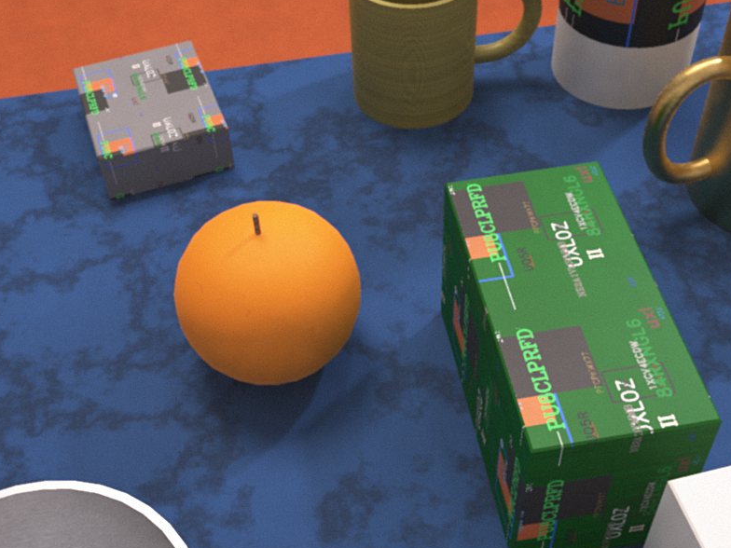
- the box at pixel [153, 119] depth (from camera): 20.7 in
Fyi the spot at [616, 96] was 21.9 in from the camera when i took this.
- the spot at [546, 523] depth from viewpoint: 14.3 in
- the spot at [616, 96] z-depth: 21.9 in
